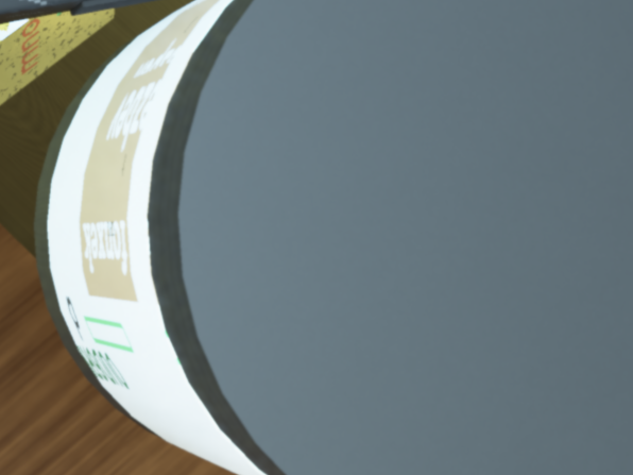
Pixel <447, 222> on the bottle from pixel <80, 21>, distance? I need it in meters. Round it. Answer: The direct distance between pixel <447, 222> on the bottle and pixel <80, 21> works out to 0.25 m.
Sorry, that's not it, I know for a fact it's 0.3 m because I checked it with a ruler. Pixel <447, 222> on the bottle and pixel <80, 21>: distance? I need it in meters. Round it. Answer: The straight-line distance between pixel <447, 222> on the bottle and pixel <80, 21> is 0.3 m.
